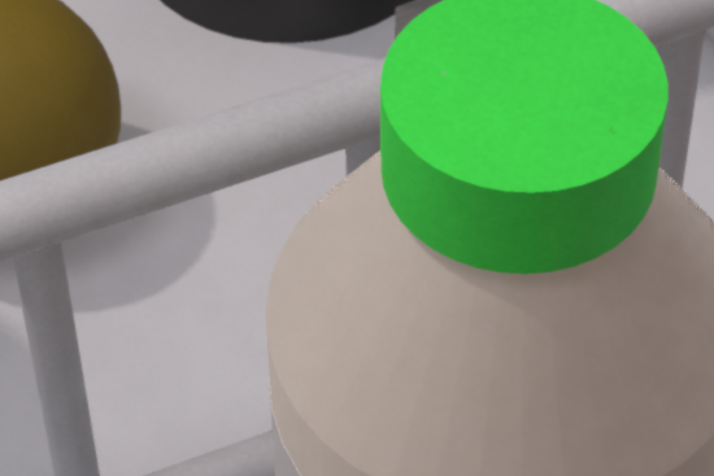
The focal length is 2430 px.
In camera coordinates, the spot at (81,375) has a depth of 32.9cm.
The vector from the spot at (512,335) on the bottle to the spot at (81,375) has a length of 8.9cm.
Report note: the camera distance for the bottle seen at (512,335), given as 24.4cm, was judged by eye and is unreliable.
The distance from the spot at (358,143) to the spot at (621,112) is 6.8cm.
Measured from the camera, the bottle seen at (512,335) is 25.9cm away.
